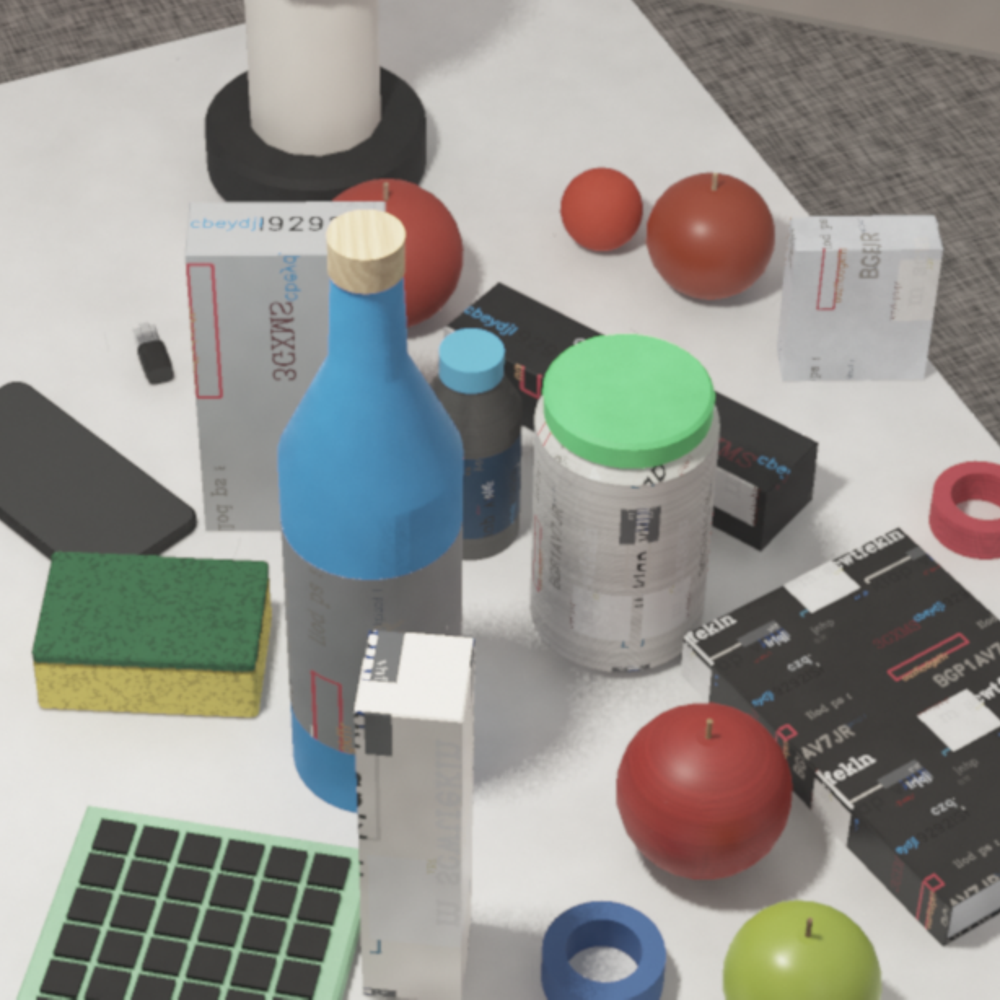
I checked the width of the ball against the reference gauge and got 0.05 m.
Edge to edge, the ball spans 0.05 m.
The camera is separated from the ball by 1.83 m.
